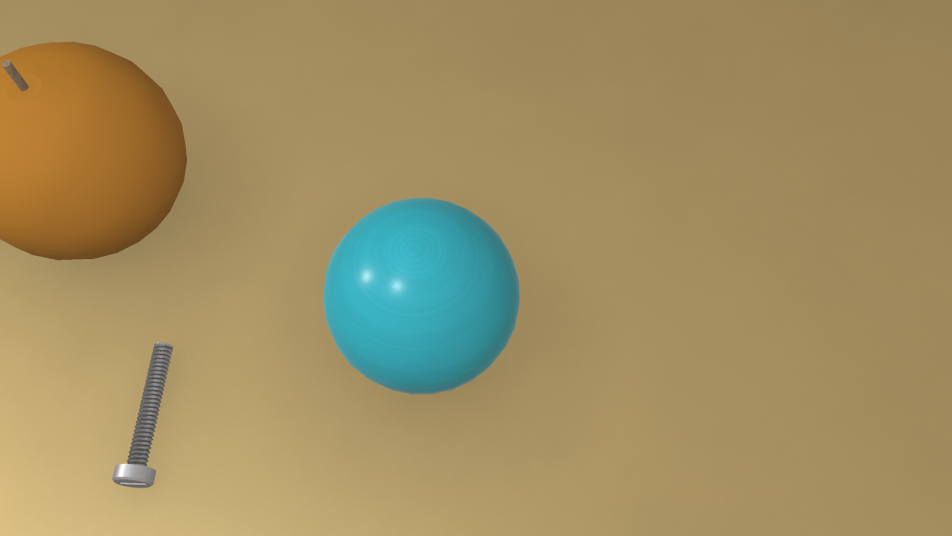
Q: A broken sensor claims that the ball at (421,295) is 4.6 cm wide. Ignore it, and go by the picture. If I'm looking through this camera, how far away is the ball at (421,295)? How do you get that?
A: Actual size ≈ 5.4 cm
Endpoints: (352, 365), (490, 227)
Size in the image = √((490 − 352)² + (365 − 227)²) = 195 px
Focal length ≈ 850 px
Distance from the camera = focal length × actual size ÷ size in the image = 850 × 5.4 ÷ 195 = 23.5 cm
